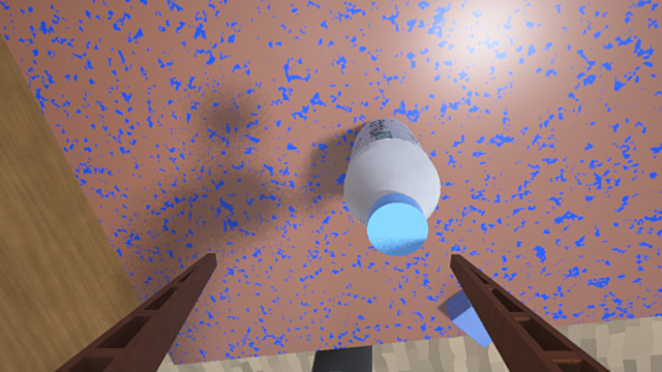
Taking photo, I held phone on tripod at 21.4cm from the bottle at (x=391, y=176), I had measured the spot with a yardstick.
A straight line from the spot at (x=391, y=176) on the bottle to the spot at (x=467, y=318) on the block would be 30.2cm long.
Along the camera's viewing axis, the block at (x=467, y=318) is 41.5cm out.
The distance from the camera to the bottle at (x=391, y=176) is 21.4cm.
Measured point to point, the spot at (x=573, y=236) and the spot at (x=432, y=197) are 29.2cm apart.
